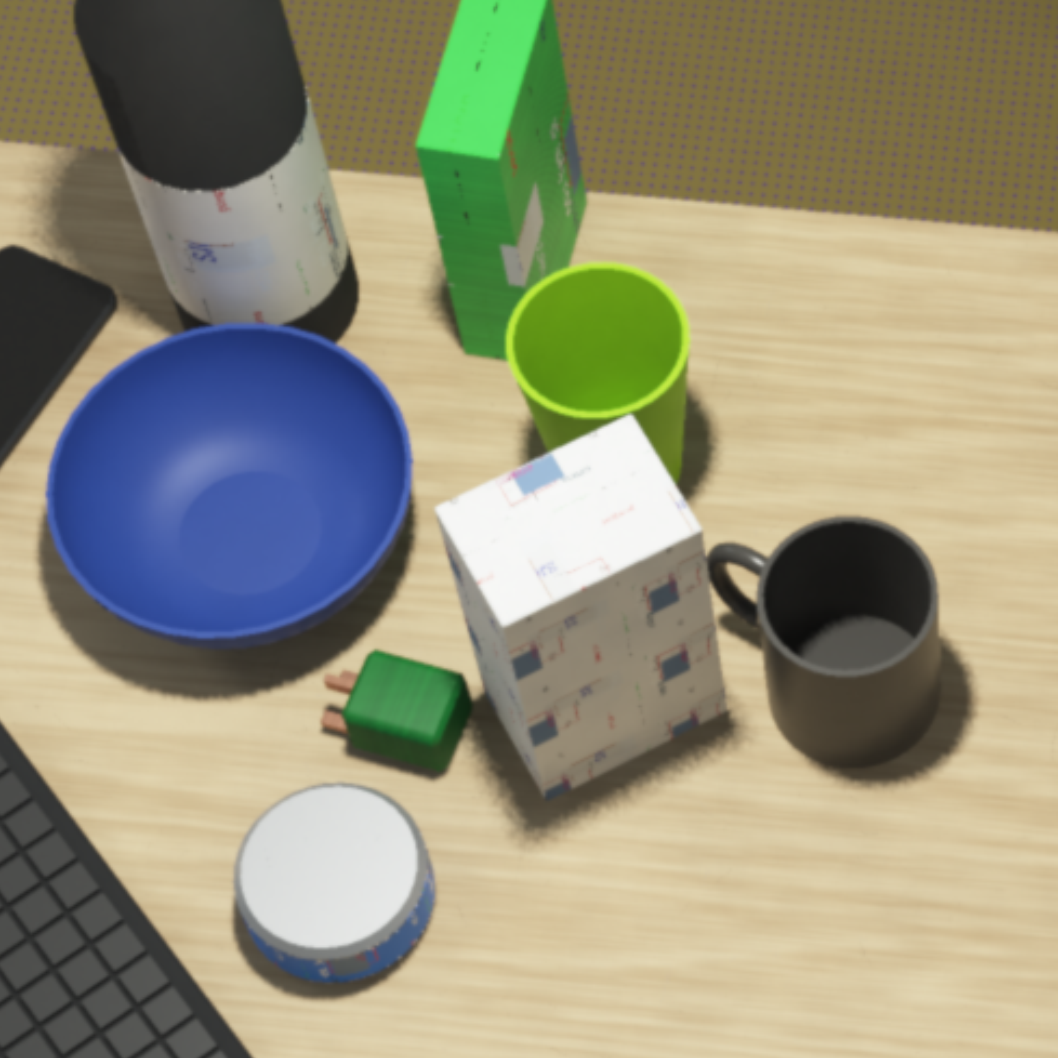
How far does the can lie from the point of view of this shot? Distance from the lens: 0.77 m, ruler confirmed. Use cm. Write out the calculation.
Distance = 77.0 cm (as stated)
No estimate is needed, so the answer is 77.0 cm.
